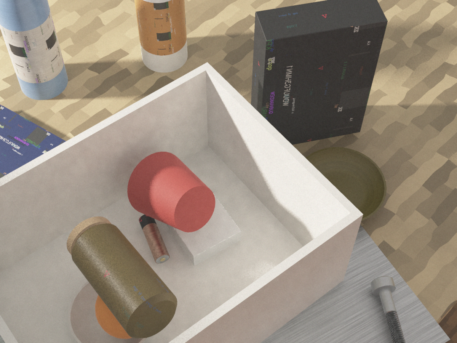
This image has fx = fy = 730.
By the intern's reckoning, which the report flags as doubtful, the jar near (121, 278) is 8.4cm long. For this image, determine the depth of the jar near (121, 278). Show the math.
Physical size ≈ 16.2 cm
Opposite edges: (81, 221), (162, 329)
Apparent size = sqrt((162 - 81)^2 + (329 - 221)^2) = 135 px
Depth = focal length * physical size / apparent size = 730 * 16.2 / 135 = 87.6 cm
